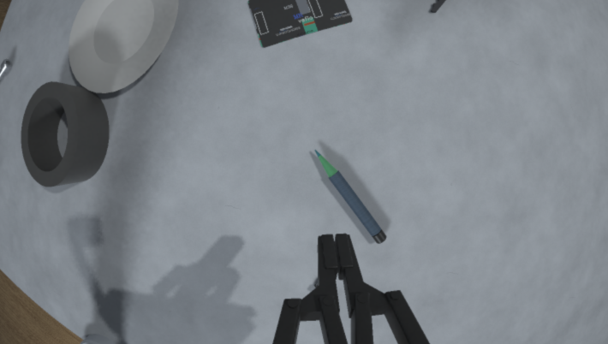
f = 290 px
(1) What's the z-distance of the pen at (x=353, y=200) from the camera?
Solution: 24.1 cm
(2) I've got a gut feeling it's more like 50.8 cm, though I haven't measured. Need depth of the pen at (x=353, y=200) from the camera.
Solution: 24.1 cm
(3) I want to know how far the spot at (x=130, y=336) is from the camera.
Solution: 28 cm
